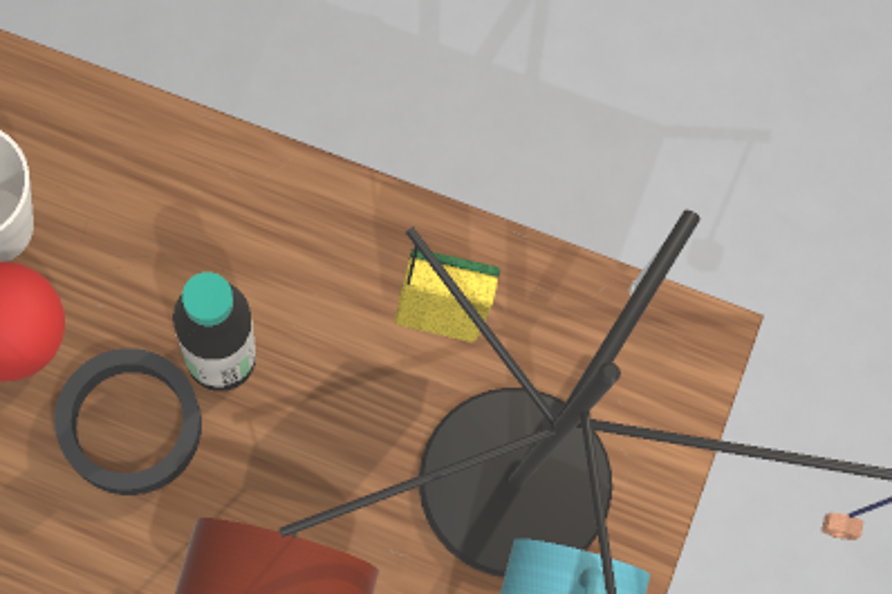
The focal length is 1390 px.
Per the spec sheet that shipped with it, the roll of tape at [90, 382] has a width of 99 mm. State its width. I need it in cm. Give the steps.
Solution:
True span = 9.9 cm (from the question)
So the width is 9.9 cm.
